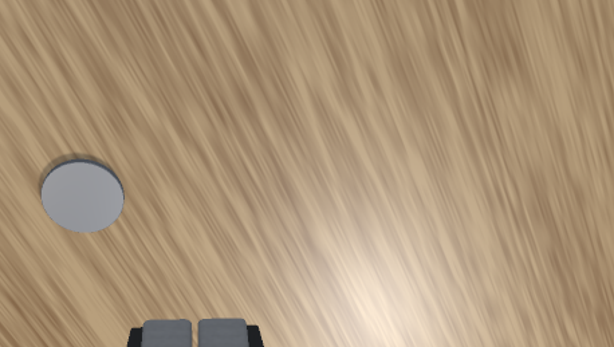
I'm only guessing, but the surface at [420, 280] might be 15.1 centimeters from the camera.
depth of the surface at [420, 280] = 24.8 centimeters.
